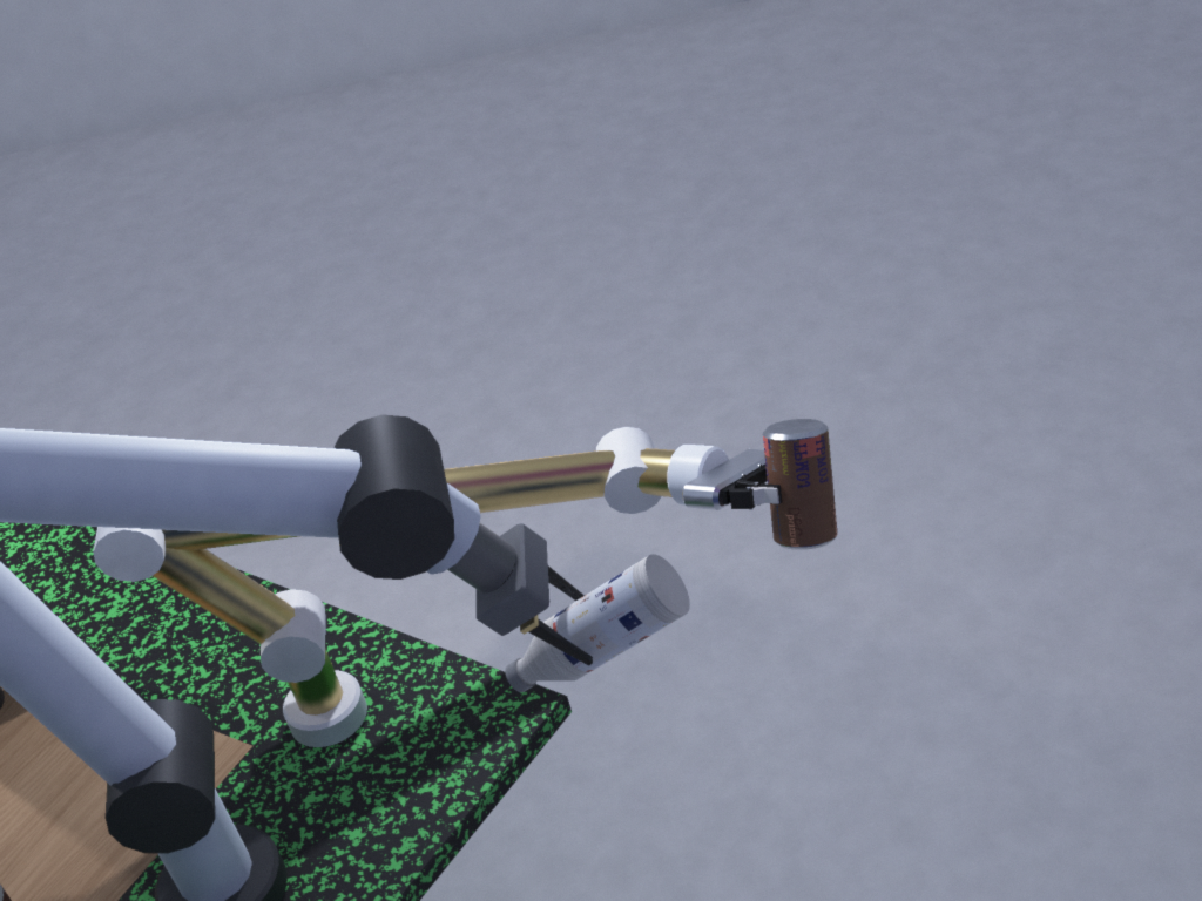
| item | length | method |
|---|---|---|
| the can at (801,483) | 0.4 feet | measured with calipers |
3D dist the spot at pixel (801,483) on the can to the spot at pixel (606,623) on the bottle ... 0.9 feet
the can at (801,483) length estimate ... 0.4 feet
